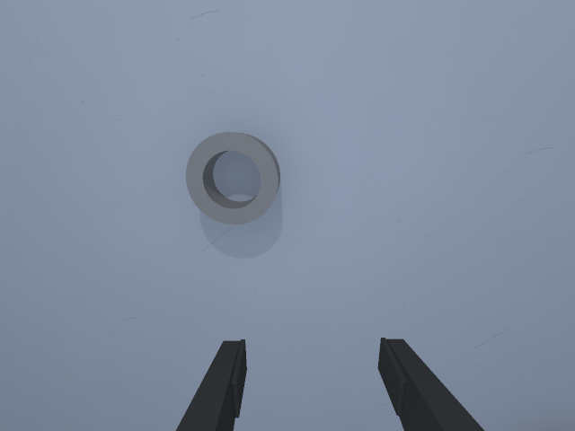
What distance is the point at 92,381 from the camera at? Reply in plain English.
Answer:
About 217 mm from the camera.
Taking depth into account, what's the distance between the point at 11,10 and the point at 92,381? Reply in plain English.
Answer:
Looks like 250 mm.
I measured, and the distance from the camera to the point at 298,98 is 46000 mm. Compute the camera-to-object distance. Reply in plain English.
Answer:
Roughly 157 mm. The 46000 mm figure must have the wrong number or unit.
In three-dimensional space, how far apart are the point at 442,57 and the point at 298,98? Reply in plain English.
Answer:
Roughly 79 mm.
